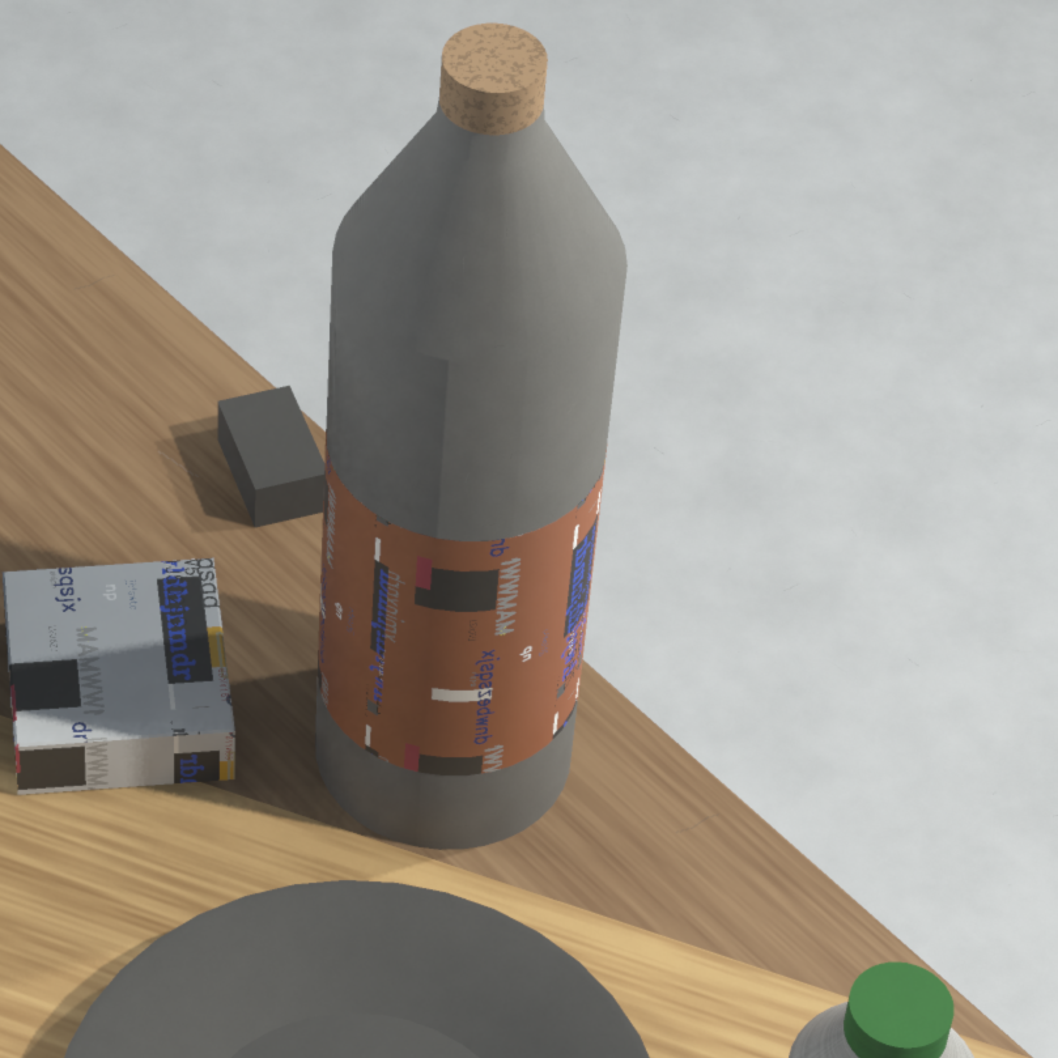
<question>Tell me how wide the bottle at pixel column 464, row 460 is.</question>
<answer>About 8.6 centimeters</answer>
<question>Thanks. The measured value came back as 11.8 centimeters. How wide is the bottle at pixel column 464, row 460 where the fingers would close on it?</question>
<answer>11.8 centimeters</answer>
